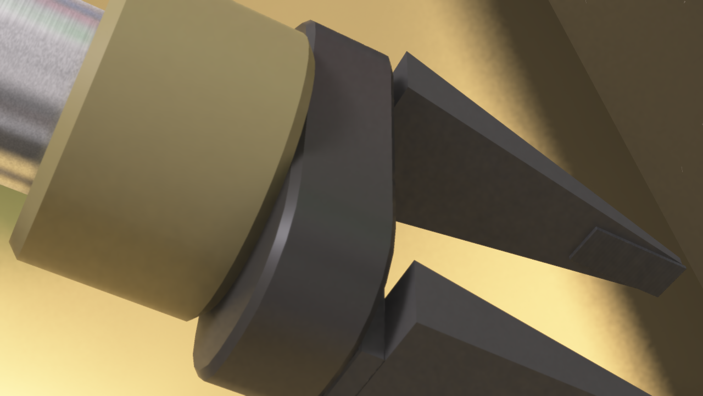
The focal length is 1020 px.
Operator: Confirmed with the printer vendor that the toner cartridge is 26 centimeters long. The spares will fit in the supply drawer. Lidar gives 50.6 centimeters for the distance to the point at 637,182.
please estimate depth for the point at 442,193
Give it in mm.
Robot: 316
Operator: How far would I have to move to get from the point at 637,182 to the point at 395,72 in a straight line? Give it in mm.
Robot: 237
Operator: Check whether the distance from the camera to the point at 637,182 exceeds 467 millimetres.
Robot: yep
